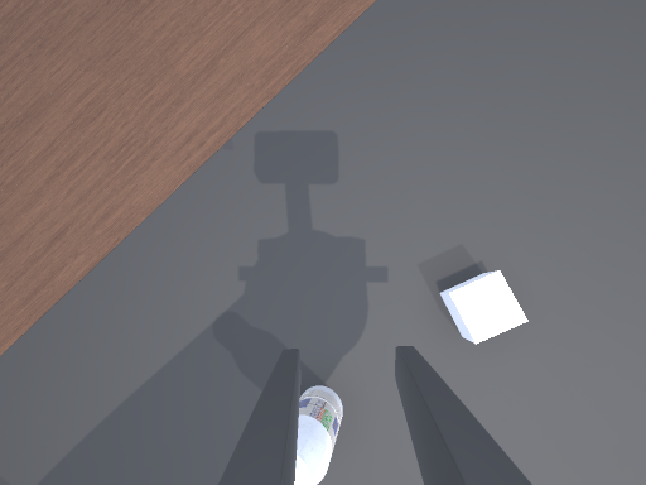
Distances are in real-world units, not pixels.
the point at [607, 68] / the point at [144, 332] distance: 558 millimetres
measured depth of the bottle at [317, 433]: 245 millimetres
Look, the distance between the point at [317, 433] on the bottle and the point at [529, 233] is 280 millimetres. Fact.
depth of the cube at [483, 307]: 306 millimetres
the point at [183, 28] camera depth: 1648 millimetres
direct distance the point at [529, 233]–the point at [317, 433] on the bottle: 280 millimetres
